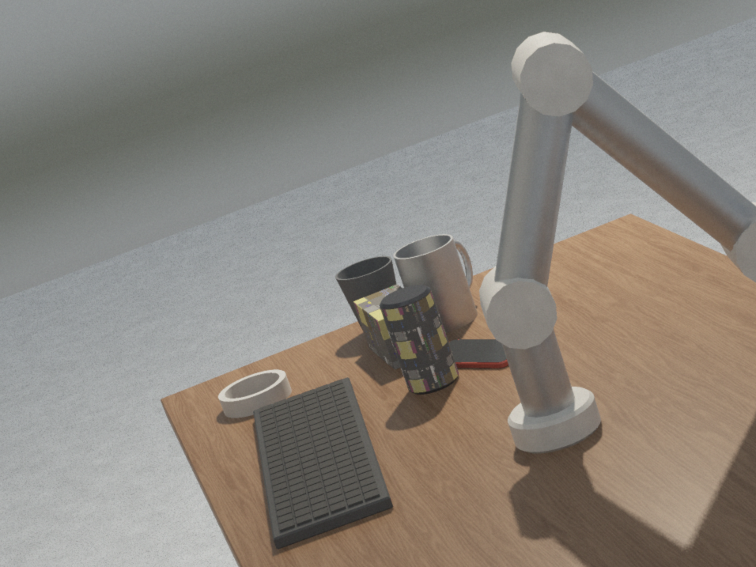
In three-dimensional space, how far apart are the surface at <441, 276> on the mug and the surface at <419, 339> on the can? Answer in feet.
0.7 feet
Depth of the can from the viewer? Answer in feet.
7.1 feet
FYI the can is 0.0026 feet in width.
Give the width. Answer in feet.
0.0026 feet can't be right. It looks like about 0.2 feet.
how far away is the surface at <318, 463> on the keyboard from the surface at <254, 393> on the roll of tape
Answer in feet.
1.2 feet
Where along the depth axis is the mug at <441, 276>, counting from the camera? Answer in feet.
7.7 feet
